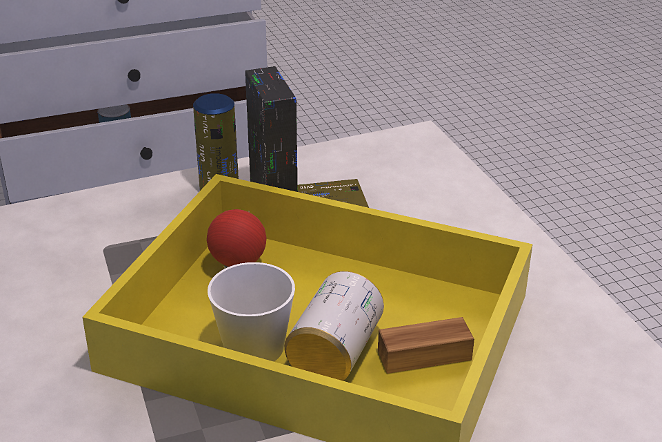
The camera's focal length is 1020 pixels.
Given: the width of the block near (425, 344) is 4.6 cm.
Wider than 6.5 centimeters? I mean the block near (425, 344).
no
